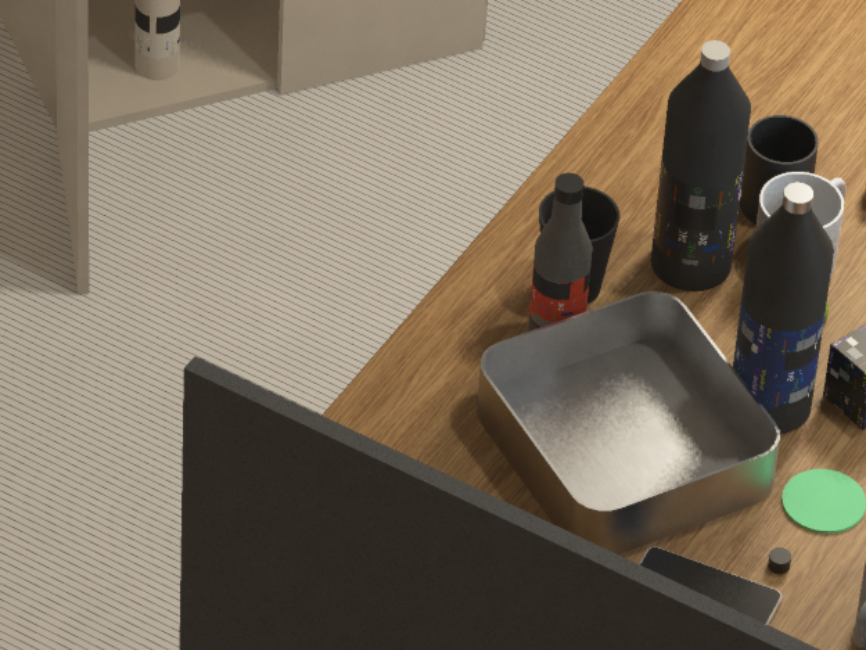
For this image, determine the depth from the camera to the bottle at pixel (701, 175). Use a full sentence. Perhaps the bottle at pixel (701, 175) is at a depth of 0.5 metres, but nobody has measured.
The camera sees the bottle at pixel (701, 175) at a depth of 5.4 metres.

